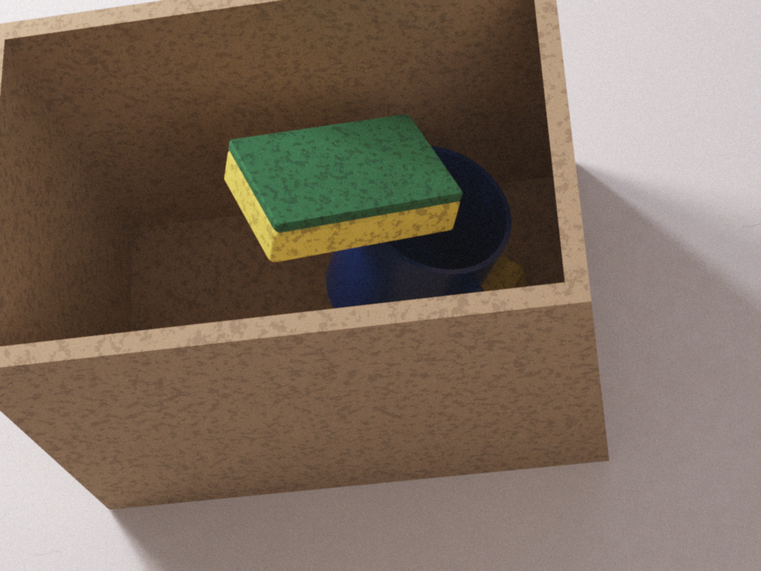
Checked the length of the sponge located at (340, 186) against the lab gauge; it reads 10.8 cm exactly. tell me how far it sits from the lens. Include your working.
Physical size ≈ 10.8 cm (as stated)
Edge pixels: (238, 203), (444, 166)
Size in the image = sqrt((444 - 238)^2 + (203 - 166)^2) = 209 px
Focal length ≈ 1530 px
Depth = focal length * physical size / size in the image = 1530 * 10.8 / 209 = 79.1 cm
